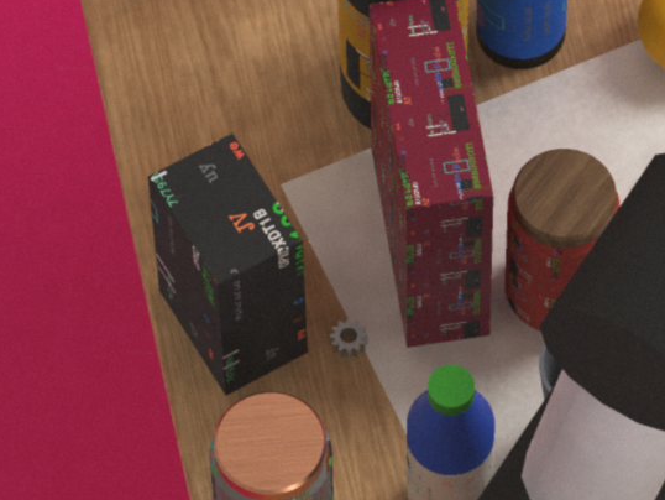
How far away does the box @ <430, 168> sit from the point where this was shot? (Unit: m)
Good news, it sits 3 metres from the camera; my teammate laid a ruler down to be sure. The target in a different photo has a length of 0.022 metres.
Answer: The box @ <430, 168> is at a depth of 3 metres.
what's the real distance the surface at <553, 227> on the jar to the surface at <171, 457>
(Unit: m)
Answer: From the surface at <553, 227> on the jar to the surface at <171, 457> it is 1.03 metres.
